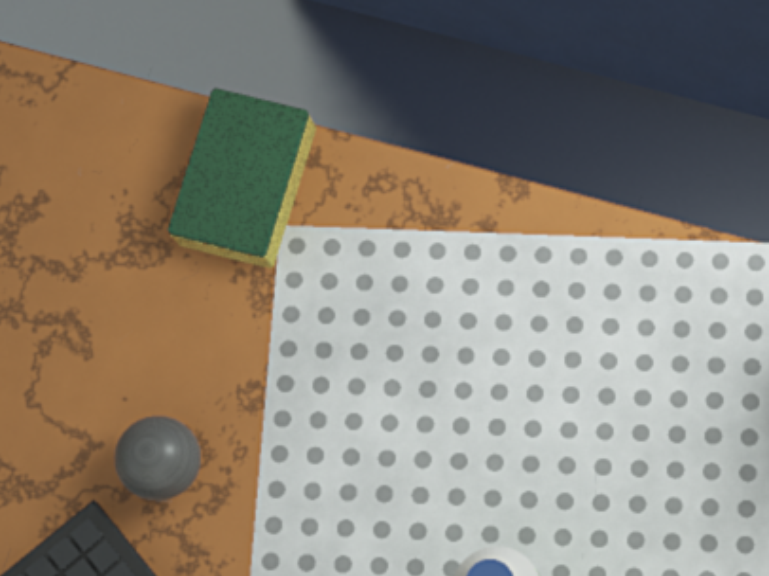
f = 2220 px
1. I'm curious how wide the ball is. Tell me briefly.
About 5 centimetres across.
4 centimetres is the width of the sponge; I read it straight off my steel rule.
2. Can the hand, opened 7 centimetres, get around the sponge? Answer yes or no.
Yes.
